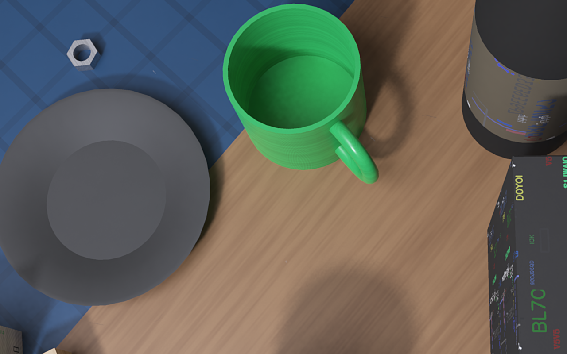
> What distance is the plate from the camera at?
0.68 m
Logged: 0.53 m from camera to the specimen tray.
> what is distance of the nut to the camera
0.71 m
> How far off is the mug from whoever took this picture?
0.68 m
